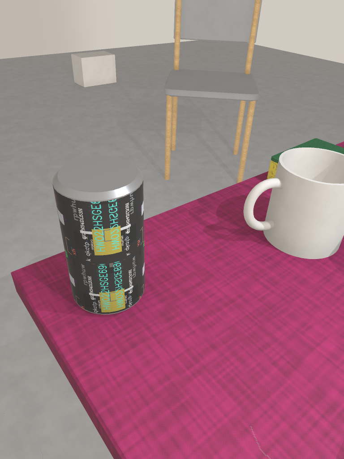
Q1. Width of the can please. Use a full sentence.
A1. Edge to edge, the can spans 6.2 cm.

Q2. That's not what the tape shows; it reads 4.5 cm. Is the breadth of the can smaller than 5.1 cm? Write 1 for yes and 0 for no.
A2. 1

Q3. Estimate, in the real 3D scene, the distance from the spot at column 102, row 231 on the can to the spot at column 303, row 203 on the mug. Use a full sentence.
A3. The spot at column 102, row 231 on the can and the spot at column 303, row 203 on the mug are 14.7 cm apart.

